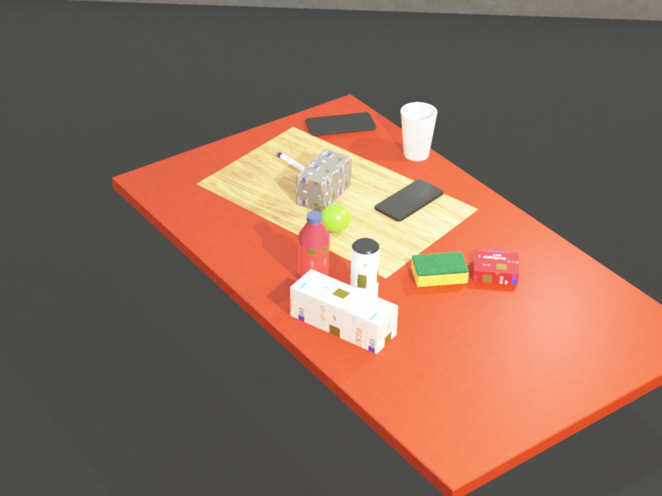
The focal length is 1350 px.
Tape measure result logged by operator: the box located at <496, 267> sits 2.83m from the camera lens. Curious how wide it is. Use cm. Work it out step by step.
Distance ~ 283.0 cm, as given
Edge pixels: (473, 265), (518, 268)
Span in pixels = sqrt((518 - 473)**2 + (268 - 265)**2) = 45 px
Real span = distance * span in pixels / focal length = 283.0 * 45 / 1350 = 9.4 cm
